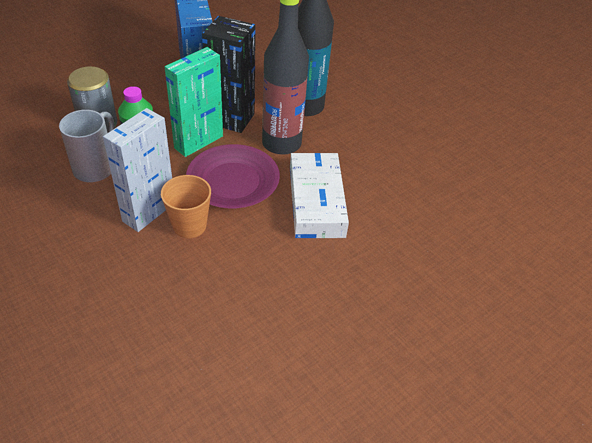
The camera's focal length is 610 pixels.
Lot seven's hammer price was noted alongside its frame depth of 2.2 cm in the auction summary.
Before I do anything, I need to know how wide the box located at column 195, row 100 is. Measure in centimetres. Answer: roughly 9.8 cm
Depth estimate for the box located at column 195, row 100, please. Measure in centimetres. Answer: roughly 105.7 cm
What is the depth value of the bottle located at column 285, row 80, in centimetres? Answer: roughly 101.6 cm
